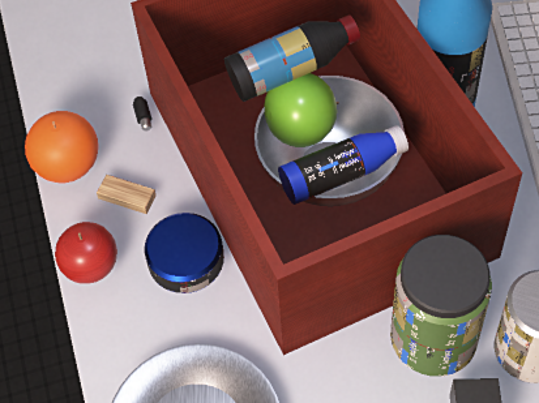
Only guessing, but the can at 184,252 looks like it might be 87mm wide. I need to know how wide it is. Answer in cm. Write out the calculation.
Depth ≈ 118.3 cm
Endpoints: (145, 253), (223, 253)
Size in pixels = 223 − 145 = 78 px
Focal length ≈ 1100 px
True size = depth × size in pixels / focal length = 118.3 × 78 / 1100 = 8.4 cm
